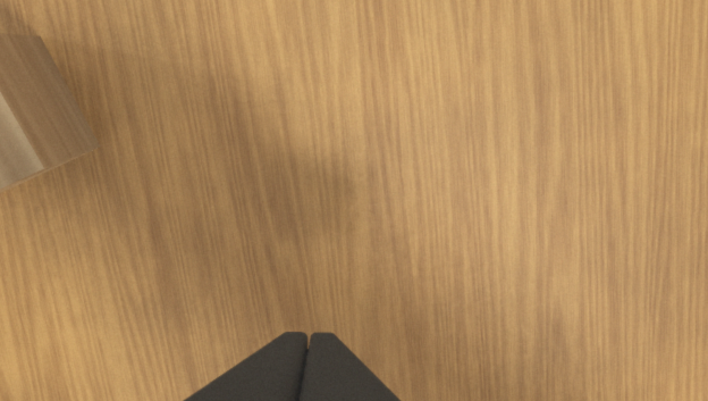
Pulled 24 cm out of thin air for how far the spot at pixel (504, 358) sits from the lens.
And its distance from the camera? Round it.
23 cm

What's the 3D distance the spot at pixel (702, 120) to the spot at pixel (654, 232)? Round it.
4 cm

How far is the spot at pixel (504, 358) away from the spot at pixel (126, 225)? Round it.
15 cm

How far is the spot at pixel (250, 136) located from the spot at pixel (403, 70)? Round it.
6 cm

